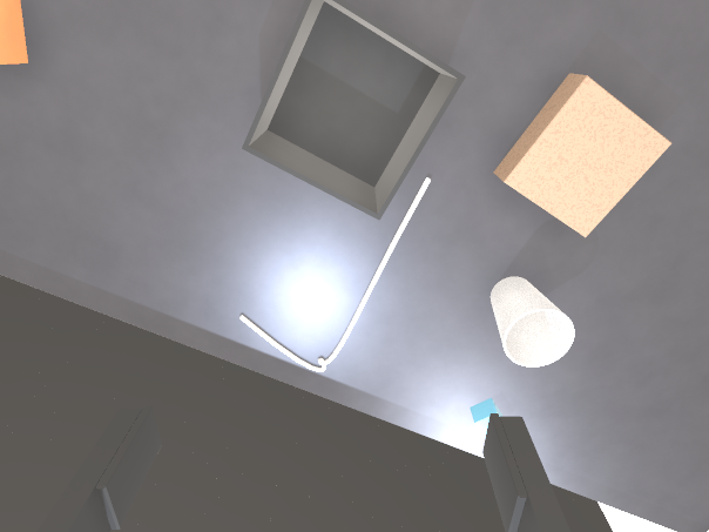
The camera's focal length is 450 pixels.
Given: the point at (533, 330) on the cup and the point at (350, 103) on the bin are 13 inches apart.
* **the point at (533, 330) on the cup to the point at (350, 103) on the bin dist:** 13 inches
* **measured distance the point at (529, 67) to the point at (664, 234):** 10.2 inches
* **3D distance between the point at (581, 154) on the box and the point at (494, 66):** 4.8 inches
